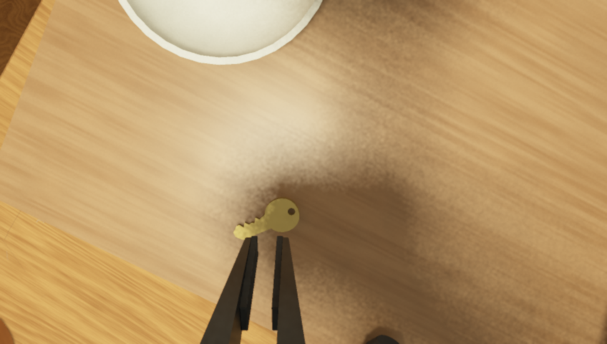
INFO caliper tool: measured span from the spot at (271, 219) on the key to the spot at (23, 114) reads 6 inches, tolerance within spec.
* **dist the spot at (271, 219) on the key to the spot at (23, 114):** 6 inches
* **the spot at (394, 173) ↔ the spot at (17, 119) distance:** 9 inches
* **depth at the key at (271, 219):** 9 inches
